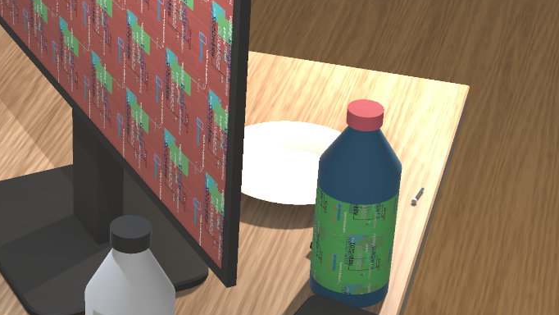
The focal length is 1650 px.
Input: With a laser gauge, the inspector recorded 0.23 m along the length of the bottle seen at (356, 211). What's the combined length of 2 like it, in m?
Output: 0.46 m.
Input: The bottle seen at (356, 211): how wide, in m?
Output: 0.09 m.
